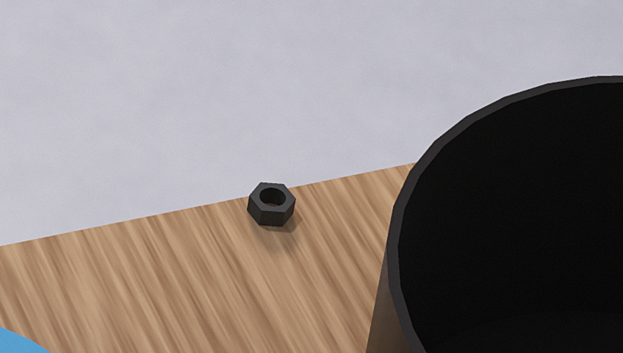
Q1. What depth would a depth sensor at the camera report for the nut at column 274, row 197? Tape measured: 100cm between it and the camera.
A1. 100cm

